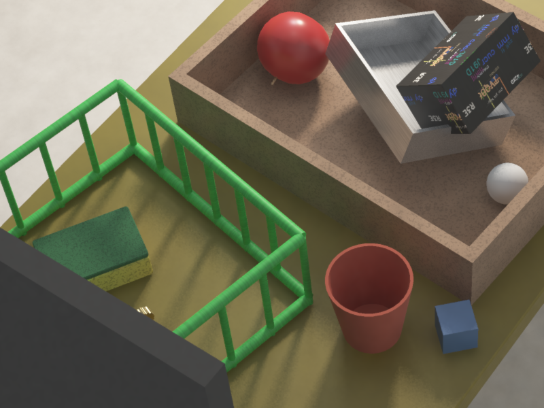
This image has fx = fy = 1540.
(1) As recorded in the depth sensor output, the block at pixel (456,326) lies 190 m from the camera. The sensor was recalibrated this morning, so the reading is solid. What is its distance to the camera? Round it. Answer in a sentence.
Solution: About 1.5 m, going by the photo. Is 190 m a typo?
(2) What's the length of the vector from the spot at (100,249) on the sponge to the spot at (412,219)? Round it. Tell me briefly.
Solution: Roughly 0.3 m.
